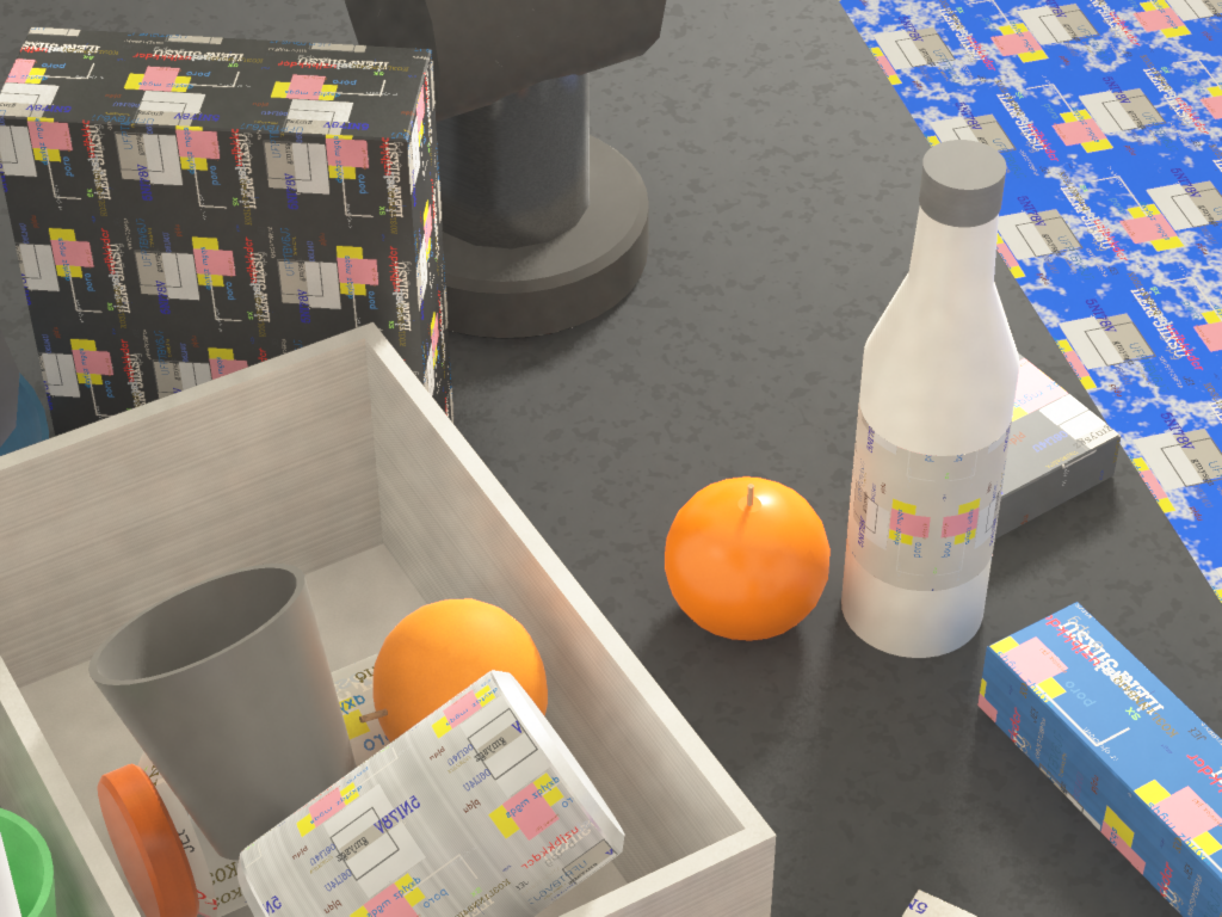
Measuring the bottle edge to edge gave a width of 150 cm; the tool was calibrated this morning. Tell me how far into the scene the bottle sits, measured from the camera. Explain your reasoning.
150 cm can't be right, so I'll go by the picture.
Actual size ≈ 5.8 cm
Endpoints: (861, 390), (1013, 406)
Size in pixels = √((1013 − 861)² + (406 − 390)²) = 153 px
Focal length ≈ 2510 px
Distance = focal length × actual size / size in pixels = 2510 × 5.8 / 153 = 95.2 cm
